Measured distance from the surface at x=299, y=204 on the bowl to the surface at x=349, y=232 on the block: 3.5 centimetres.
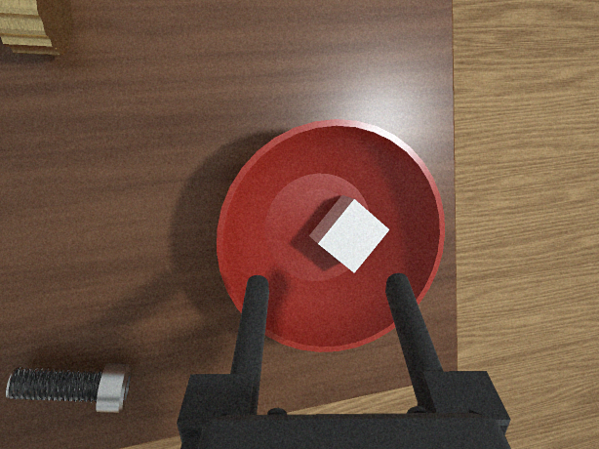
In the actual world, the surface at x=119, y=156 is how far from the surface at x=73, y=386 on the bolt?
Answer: 12.2 centimetres.
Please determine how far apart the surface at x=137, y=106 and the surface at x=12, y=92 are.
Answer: 5.8 centimetres.
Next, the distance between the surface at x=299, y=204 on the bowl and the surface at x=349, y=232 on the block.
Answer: 3.5 centimetres.
